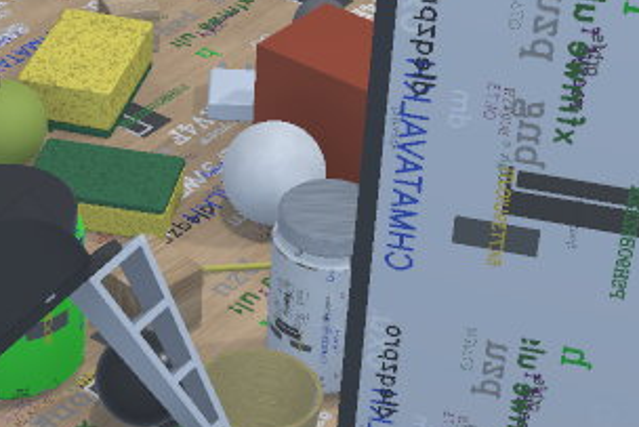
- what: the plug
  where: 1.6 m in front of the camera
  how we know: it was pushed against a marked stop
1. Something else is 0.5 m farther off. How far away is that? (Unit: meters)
2.1 m
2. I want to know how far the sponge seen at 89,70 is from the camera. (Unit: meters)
Approx. 1.57 m
